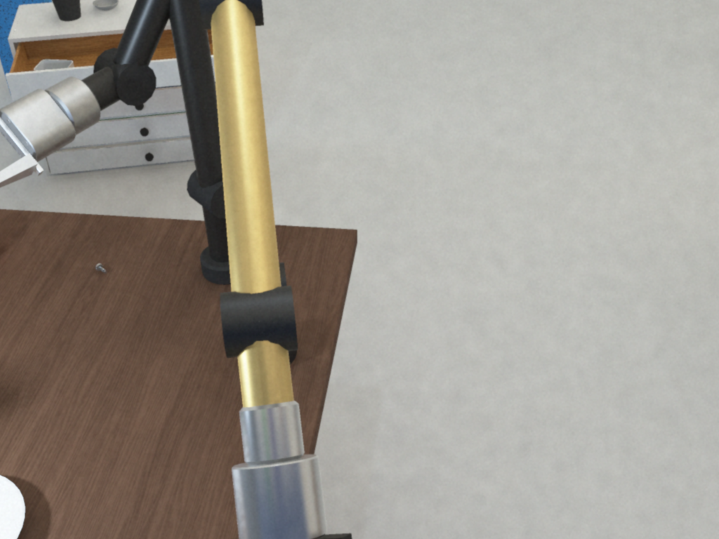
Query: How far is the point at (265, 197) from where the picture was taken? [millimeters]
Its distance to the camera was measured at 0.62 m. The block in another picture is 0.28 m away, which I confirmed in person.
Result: 620 millimetres.
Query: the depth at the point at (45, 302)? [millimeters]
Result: The depth is 1082 millimetres.
